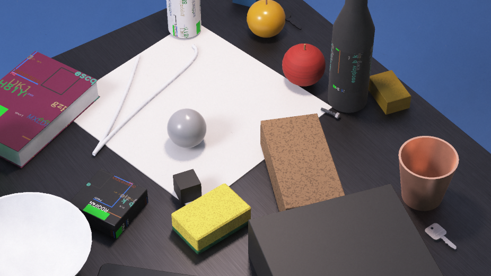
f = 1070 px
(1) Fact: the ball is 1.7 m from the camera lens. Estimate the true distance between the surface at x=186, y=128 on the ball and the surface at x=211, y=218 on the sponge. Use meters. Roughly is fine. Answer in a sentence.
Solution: From the surface at x=186, y=128 on the ball to the surface at x=211, y=218 on the sponge it is 0.2 m.
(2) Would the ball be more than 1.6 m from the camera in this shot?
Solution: yes
